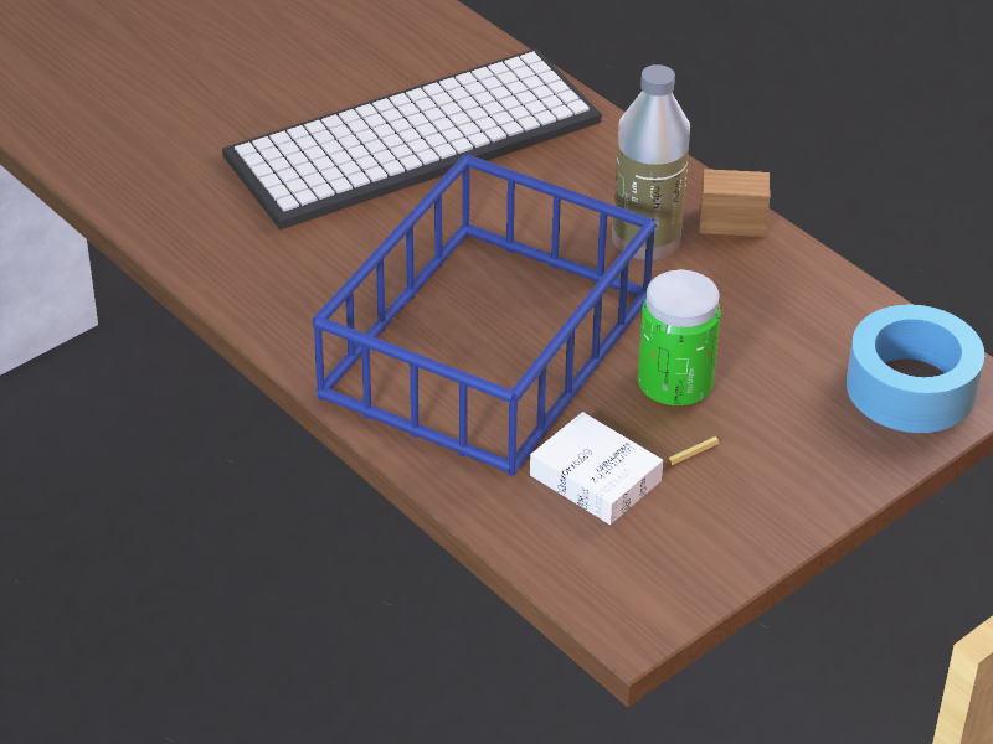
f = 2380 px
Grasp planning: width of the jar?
approx. 0.07 m
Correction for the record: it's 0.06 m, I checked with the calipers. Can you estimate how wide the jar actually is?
0.06 m
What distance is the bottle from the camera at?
approx. 1.97 m
